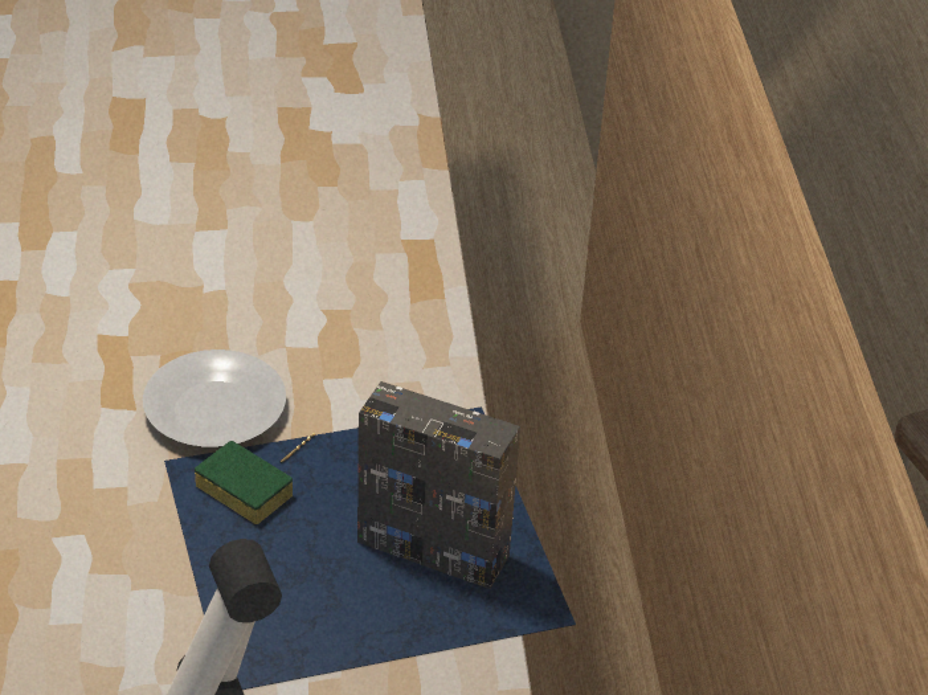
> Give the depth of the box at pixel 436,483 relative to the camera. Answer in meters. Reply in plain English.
It's 2.23 m away.
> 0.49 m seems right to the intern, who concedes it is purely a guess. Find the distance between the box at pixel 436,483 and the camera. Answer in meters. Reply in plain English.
Roughly 2.23 m from the viewpoint.
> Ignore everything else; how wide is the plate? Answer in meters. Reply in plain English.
Approximately 0.18 m.
